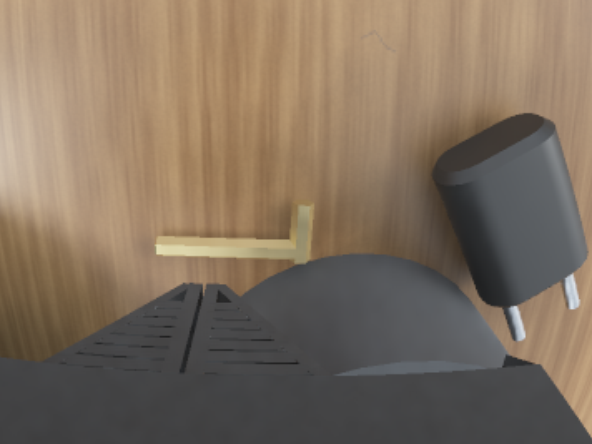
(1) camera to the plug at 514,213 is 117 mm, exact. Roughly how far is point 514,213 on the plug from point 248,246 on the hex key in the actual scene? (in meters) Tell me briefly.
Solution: Point 514,213 on the plug and point 248,246 on the hex key are 0.065 m apart.
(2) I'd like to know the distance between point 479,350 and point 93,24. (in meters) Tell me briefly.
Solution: In the real scene, point 479,350 and point 93,24 are separated by 0.112 m, point to point.
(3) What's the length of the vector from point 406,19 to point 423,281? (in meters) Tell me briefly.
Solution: In the real scene, point 406,19 and point 423,281 are separated by 0.064 m, point to point.
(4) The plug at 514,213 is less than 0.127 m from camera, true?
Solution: yes
